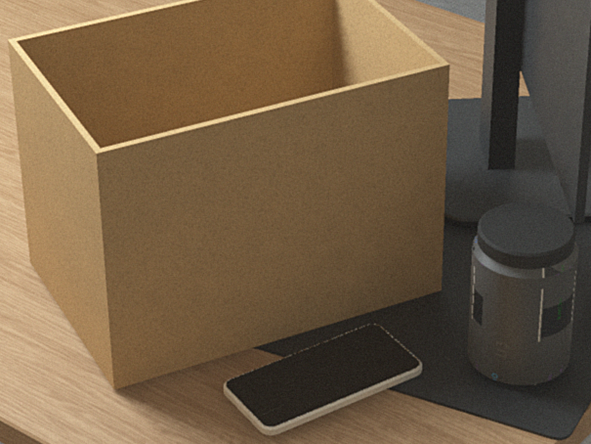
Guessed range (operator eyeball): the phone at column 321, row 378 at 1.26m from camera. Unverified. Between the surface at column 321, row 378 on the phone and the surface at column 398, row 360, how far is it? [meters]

0.07m.

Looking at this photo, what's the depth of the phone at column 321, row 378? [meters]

1.51m.

